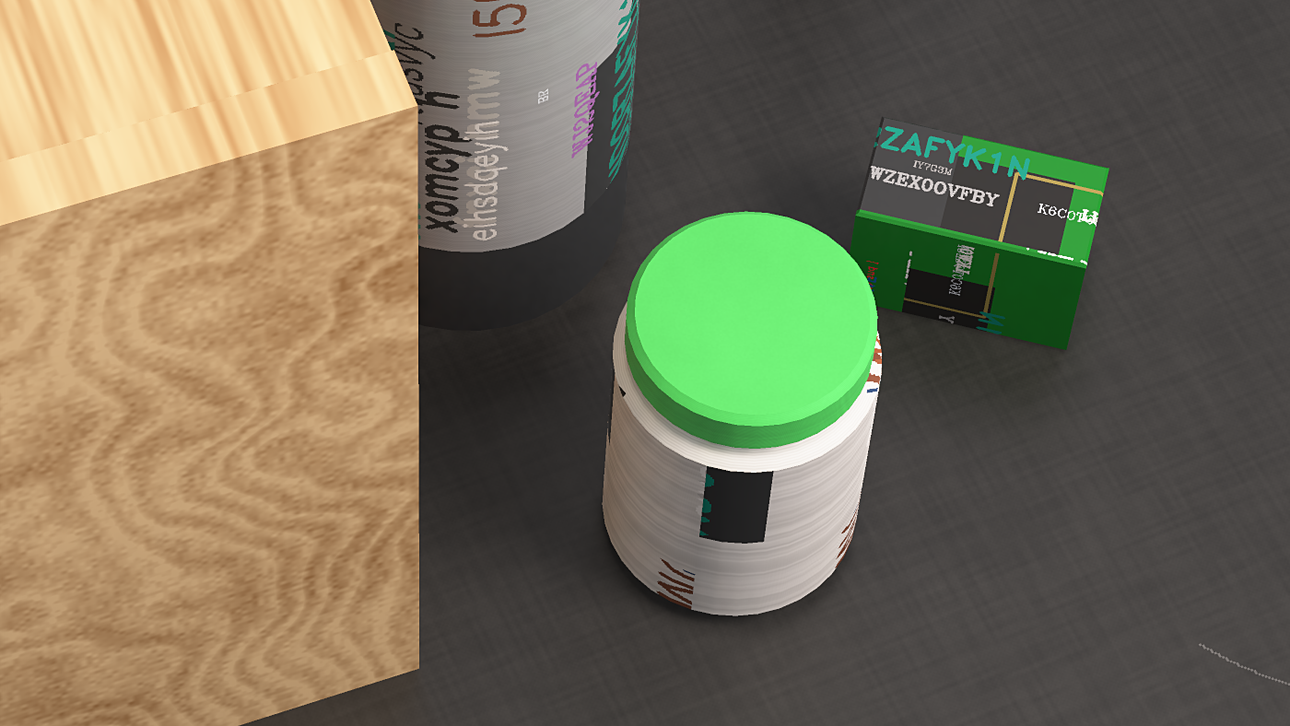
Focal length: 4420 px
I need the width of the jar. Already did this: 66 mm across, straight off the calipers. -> 66 mm
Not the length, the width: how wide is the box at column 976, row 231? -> ~62 mm
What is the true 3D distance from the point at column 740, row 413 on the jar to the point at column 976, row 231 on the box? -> ~128 mm
